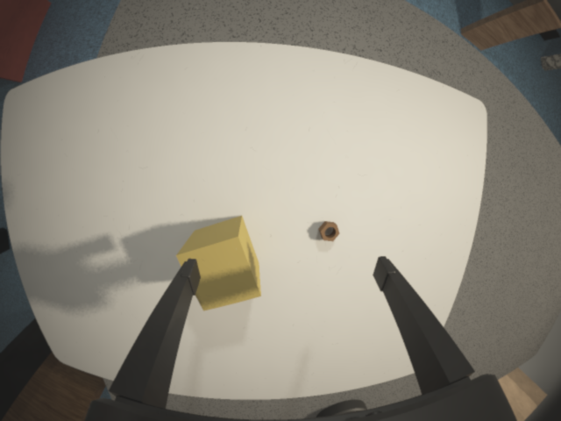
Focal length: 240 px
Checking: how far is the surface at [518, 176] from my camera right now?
Approx. 9.5 inches.
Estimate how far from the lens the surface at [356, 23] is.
Approx. 7 inches.
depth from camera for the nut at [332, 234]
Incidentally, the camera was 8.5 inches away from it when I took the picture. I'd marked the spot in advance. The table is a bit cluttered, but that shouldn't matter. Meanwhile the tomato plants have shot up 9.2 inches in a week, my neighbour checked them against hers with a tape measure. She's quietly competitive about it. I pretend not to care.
8.5 inches.
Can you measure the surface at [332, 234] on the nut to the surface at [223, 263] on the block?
Approx. 4.2 inches.
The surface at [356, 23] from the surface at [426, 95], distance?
Approx. 4.1 inches.
